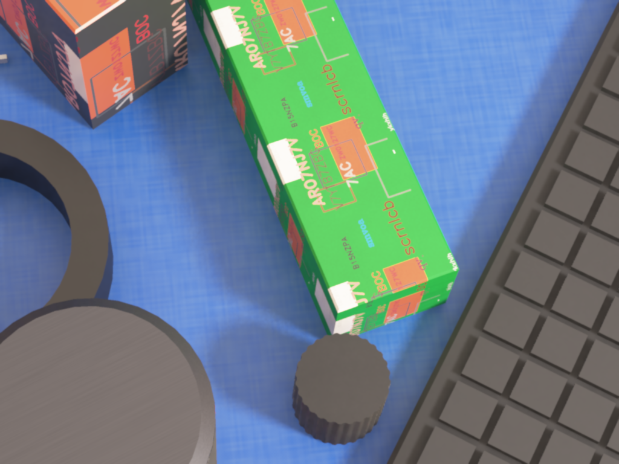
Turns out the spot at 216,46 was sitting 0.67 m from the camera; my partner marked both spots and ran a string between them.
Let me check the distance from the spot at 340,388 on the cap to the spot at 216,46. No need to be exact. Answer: 0.18 m
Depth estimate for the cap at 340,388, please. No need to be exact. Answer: 0.6 m
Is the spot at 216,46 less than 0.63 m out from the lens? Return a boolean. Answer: false
